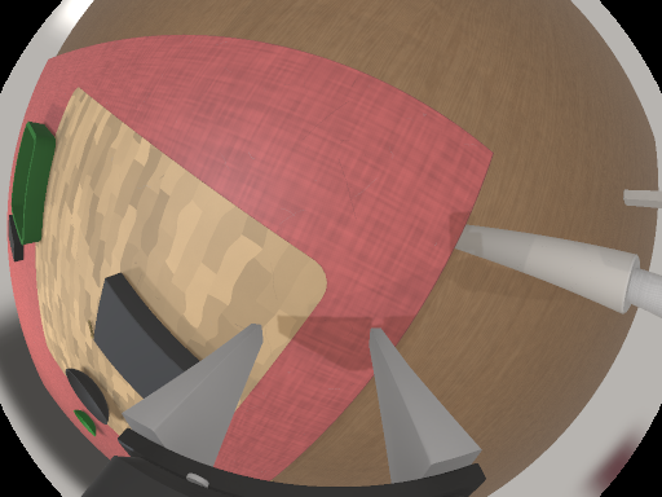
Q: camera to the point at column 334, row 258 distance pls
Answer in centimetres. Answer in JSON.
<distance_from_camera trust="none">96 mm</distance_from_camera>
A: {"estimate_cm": 12.6}
